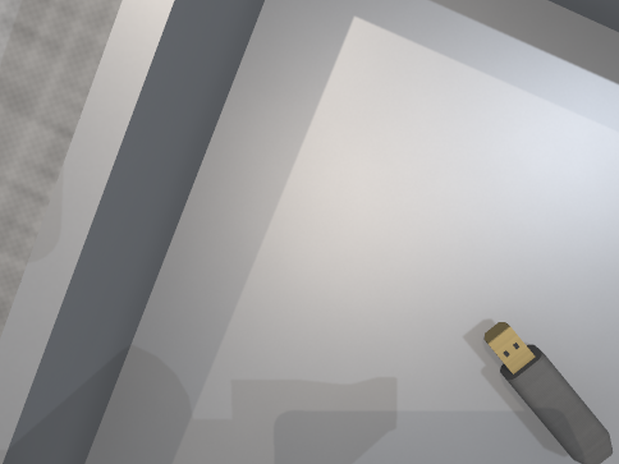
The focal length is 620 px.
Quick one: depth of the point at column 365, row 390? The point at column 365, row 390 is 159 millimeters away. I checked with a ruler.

159 millimeters

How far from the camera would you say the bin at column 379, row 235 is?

153 millimeters

